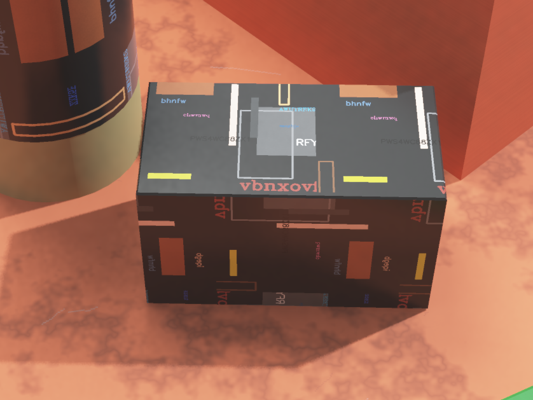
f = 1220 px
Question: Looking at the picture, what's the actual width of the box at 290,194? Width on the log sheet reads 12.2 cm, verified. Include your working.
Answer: Actual span ≈ 12.2 cm, as given
Answer: 12.2 cm
